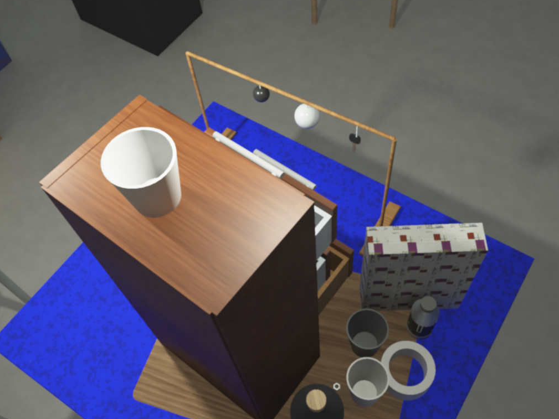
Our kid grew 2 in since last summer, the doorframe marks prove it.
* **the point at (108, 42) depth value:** 115 in.
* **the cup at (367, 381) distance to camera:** 47 in.
